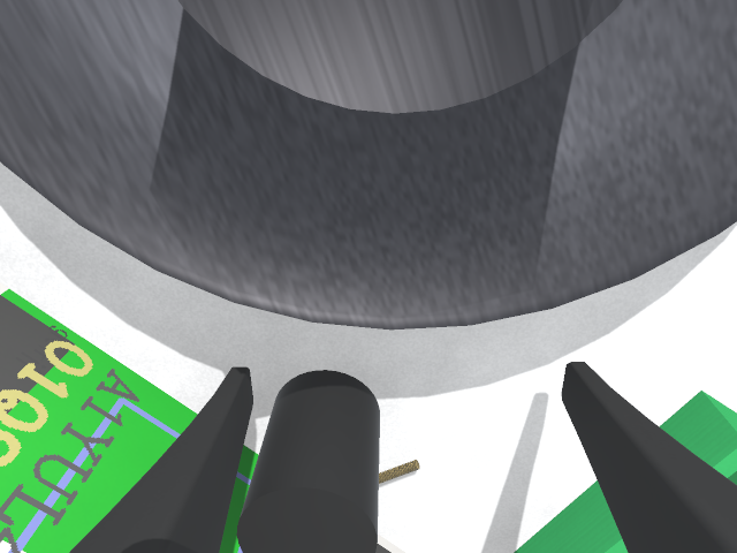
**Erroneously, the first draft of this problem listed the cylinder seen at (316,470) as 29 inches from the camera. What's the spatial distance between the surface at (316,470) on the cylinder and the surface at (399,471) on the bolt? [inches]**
2 inches

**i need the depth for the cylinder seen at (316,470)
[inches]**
4.5 inches

